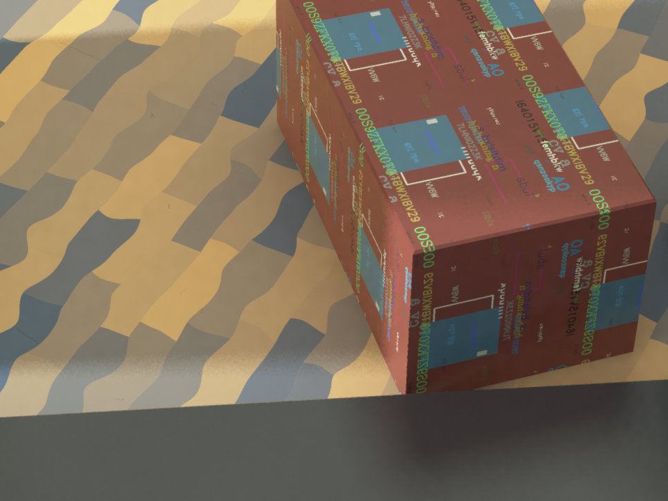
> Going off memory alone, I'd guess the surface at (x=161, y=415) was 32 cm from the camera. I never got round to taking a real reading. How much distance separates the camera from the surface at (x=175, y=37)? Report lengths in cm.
around 79.1 cm
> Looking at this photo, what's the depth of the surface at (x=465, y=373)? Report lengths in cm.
around 66.4 cm
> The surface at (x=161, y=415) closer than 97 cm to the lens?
yep
